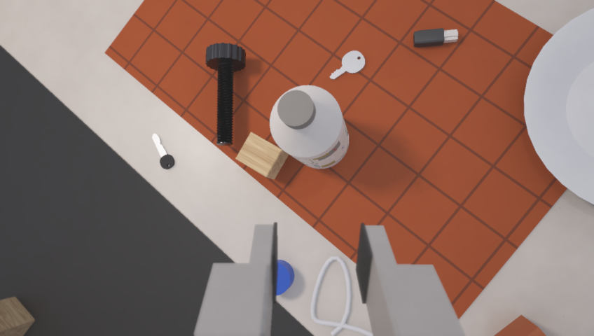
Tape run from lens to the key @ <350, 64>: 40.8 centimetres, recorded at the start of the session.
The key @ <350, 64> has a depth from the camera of 40.8 centimetres.
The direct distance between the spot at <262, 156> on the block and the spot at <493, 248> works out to 24.2 centimetres.
